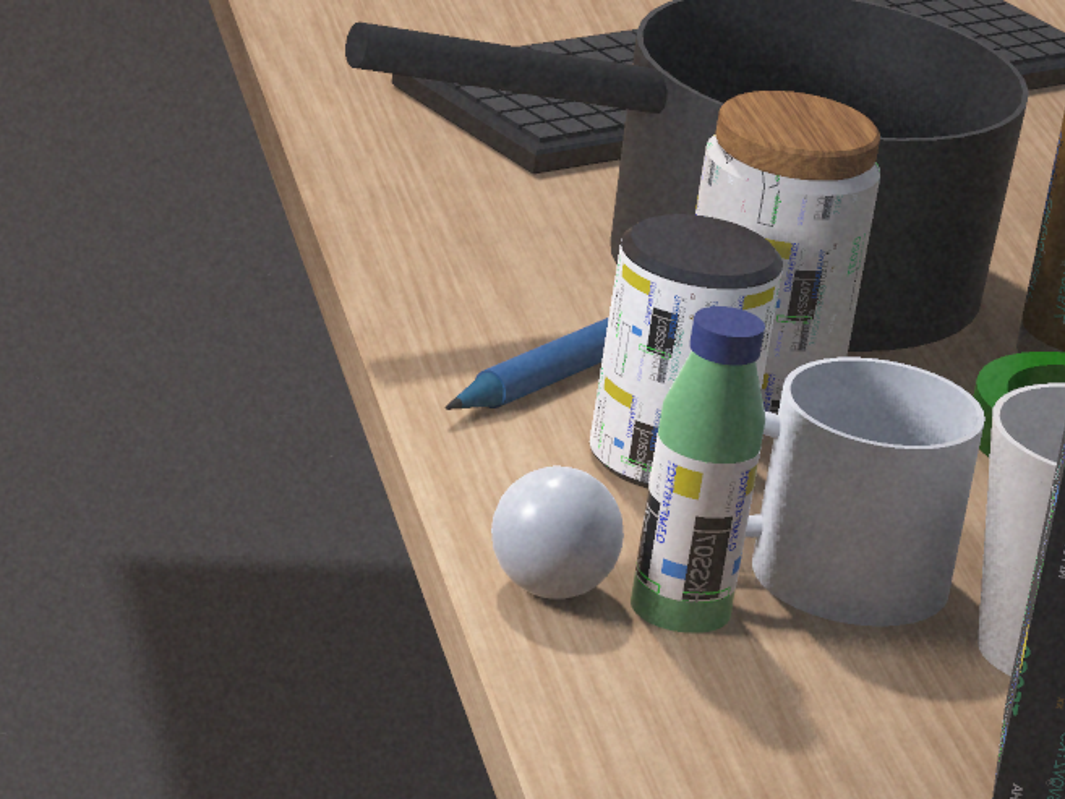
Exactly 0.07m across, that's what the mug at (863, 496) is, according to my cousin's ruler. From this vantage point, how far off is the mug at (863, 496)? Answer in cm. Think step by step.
Real size ~ 7.0 cm (as stated)
Opposite edges: (768, 472), (965, 511)
Size in pixels = sqrt((965 - 768)**2 + (511 - 472)**2) = 201 px
Focal length ~ 4150 px
Distance = focal length * real size / size in pixels = 4150 * 7.0 / 201 = 144.5 cm
